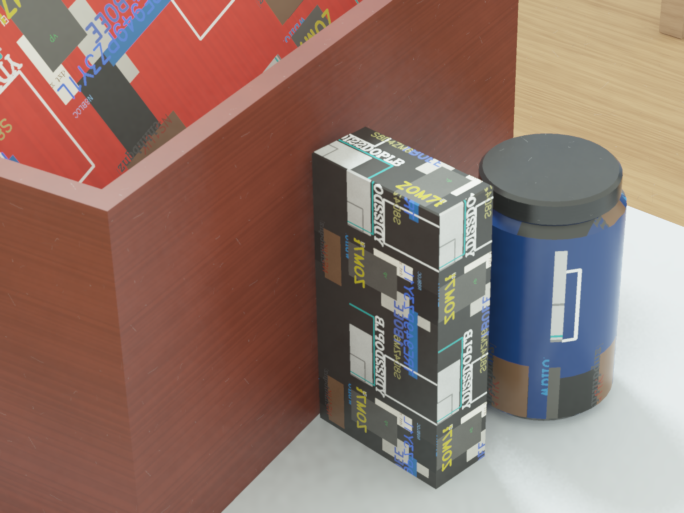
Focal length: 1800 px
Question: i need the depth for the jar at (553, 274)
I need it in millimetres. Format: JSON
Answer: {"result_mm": 946}

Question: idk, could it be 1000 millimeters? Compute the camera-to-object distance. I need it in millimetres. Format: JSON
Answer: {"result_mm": 946}

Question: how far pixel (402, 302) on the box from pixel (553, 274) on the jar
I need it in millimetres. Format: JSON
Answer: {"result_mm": 87}

